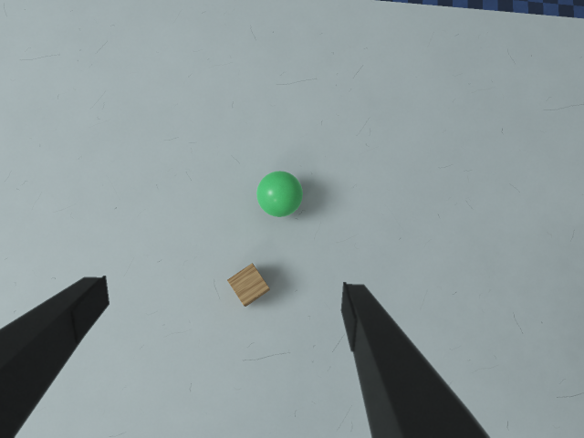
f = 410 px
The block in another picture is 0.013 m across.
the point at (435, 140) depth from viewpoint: 0.392 m.
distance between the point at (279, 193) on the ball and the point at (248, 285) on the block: 0.078 m.
